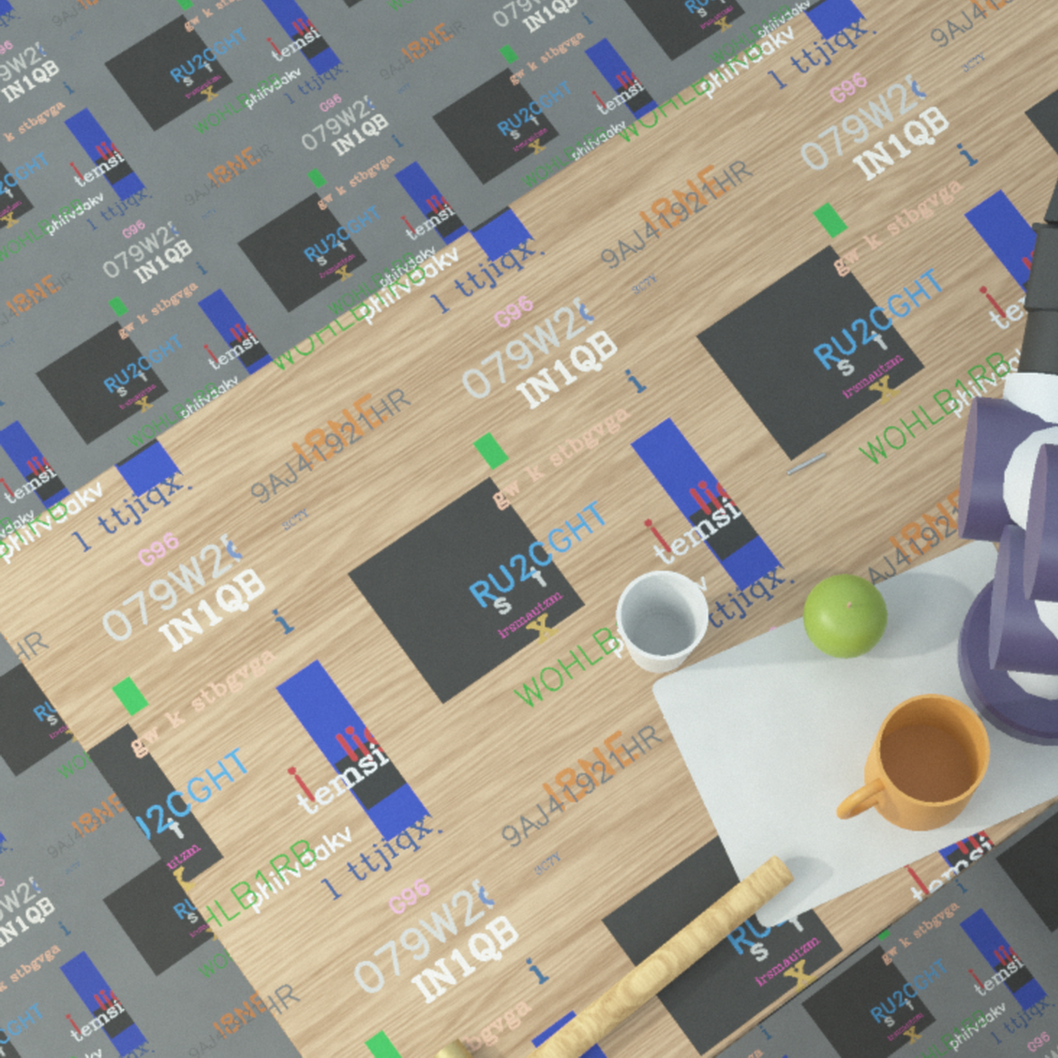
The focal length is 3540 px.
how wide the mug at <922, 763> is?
~0.08 metres
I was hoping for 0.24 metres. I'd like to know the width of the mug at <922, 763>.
~0.08 metres
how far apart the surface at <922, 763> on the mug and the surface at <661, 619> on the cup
~0.23 metres
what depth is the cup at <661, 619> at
~2.75 metres
